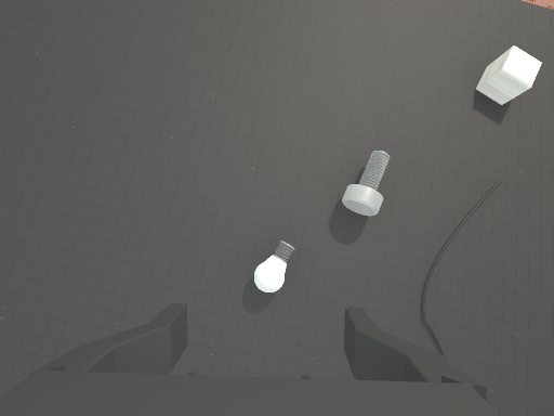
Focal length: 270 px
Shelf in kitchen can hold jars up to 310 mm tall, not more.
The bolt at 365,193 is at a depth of 262 mm.
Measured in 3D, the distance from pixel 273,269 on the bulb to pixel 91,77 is 283 mm.
